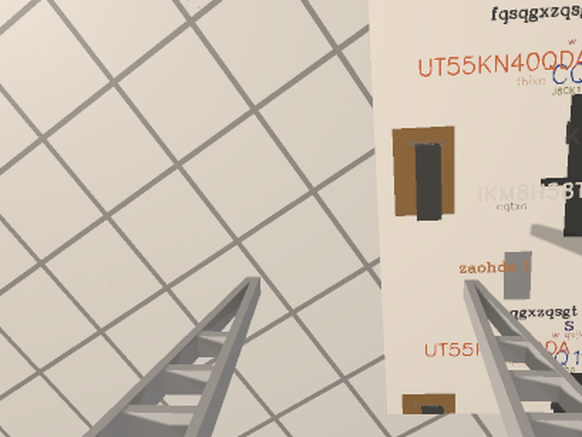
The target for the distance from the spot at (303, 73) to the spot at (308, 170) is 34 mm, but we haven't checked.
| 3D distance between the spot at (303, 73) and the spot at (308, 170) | 42 mm |
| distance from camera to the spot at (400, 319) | 271 mm |
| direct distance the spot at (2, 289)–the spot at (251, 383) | 133 mm |
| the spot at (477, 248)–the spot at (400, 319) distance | 51 mm |
